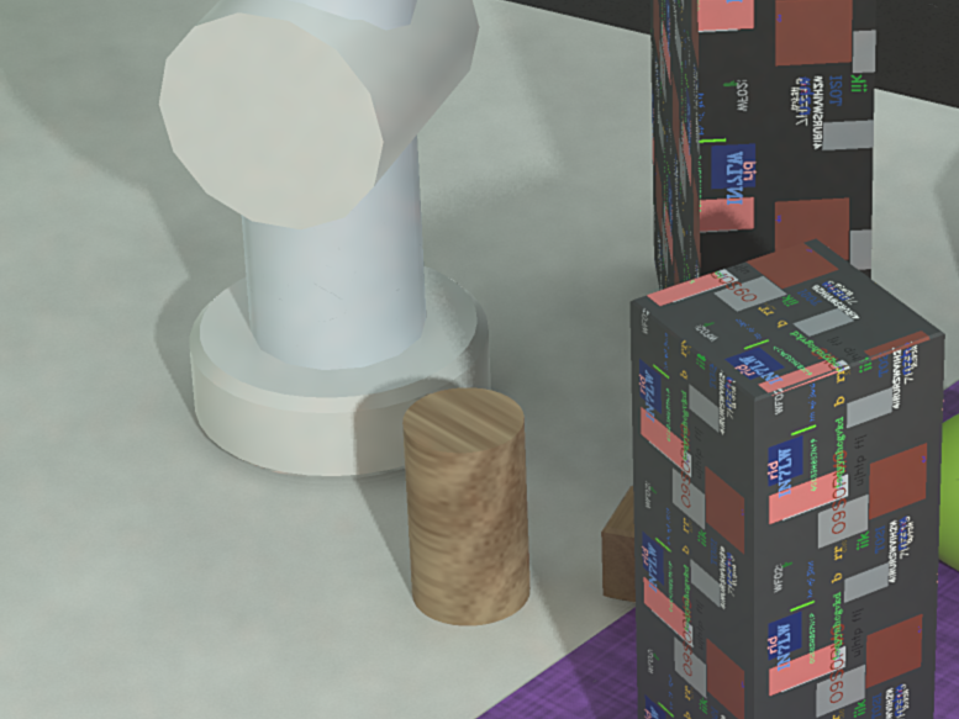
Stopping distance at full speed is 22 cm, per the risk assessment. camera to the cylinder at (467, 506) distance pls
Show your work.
Actual span ~ 8.2 cm
Opposite edges: (461, 387), (473, 625)
Span in the image = sqrt((473 - 461)**2 + (625 - 387)**2) = 238 px
Focal length ~ 4000 px
Depth = focal length * actual span / span in the image = 4000 * 8.2 / 238 = 137.8 cm
